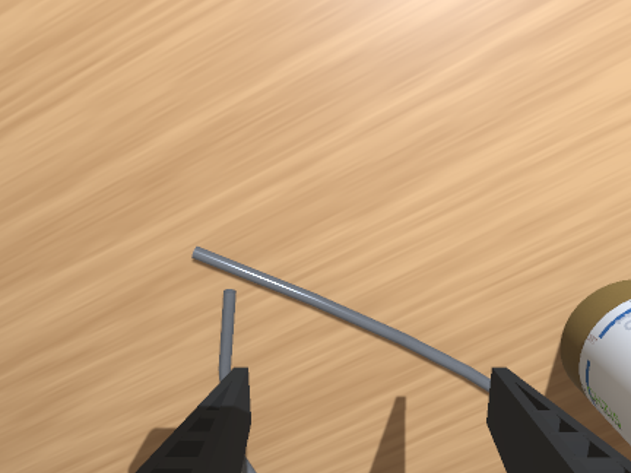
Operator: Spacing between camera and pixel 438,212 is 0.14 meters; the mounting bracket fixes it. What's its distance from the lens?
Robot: The depth is 0.14 meters.
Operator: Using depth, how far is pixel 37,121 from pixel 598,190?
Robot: It comes to 0.18 meters.
